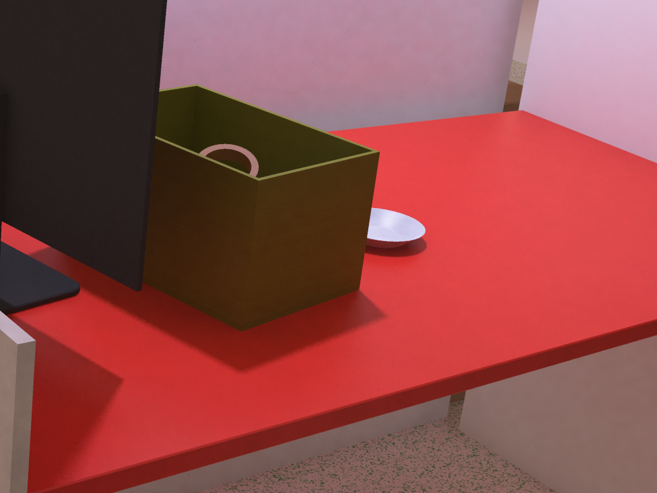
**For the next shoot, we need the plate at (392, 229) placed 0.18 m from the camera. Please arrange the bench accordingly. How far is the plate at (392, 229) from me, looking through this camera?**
Approx. 2.32 m

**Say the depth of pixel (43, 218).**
Approx. 1.81 m

